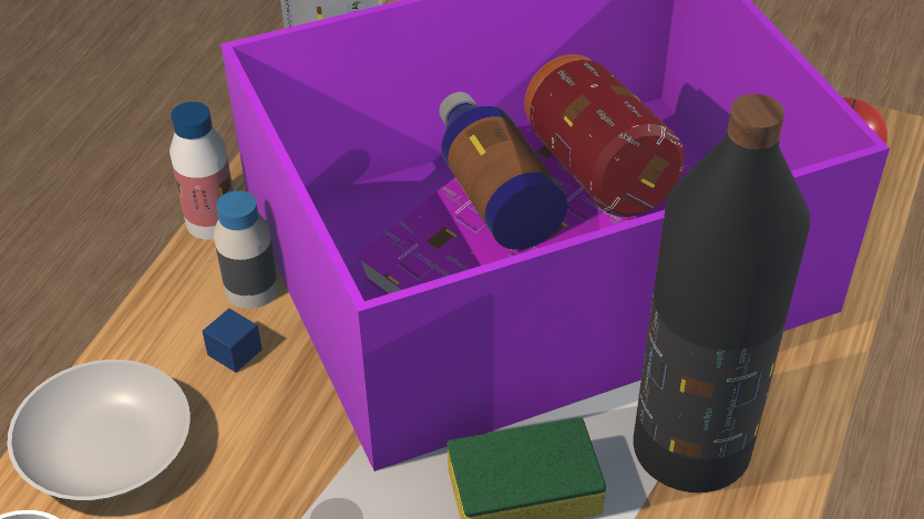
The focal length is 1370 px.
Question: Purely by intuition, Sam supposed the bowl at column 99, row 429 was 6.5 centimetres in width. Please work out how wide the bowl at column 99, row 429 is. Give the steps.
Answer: Distance ≈ 98.6 cm
Edges: (11, 459), (187, 401)
Span in pixels = √((187 − 11)² + (459 − 401)²) = 185 px
True span = distance × span in pixels ÷ focal length = 98.6 × 185 ÷ 1370 = 13.3 cm
